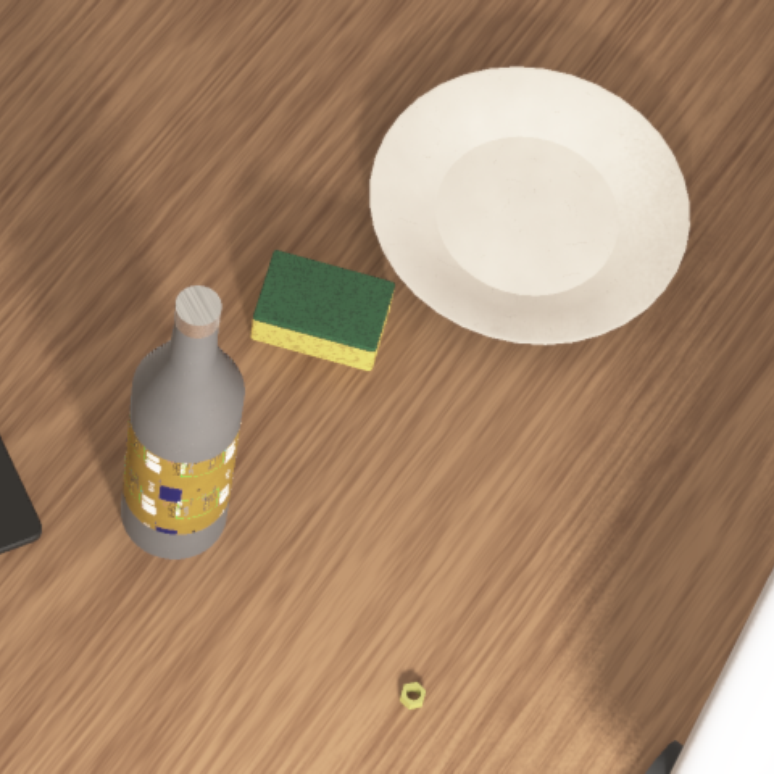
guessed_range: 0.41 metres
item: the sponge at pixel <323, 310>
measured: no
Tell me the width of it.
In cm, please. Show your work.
Depth ~ 280.6 cm
Endpoints: (261, 293), (383, 327)
Span in pixels = sqrt((383 - 261)**2 + (327 - 293)**2) = 127 px
Focal length ~ 3830 px
True span = depth * span in pixels / focal length = 280.6 * 127 / 3830 = 9.3 cm
